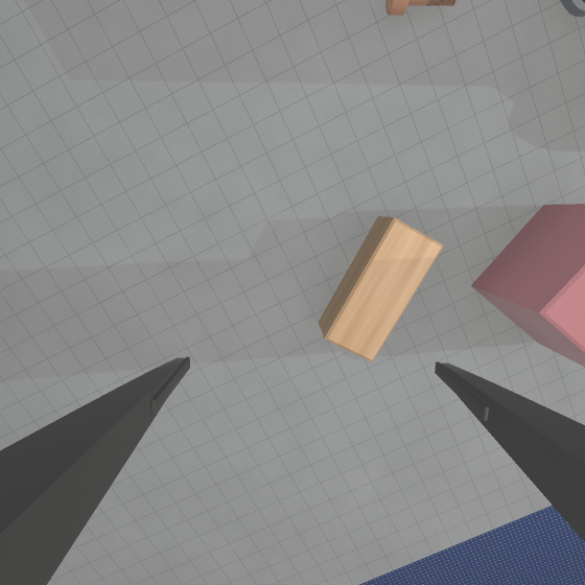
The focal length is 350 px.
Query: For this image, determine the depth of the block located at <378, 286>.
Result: approximately 6.8 inches
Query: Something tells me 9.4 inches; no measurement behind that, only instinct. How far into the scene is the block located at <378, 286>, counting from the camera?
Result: approximately 6.8 inches
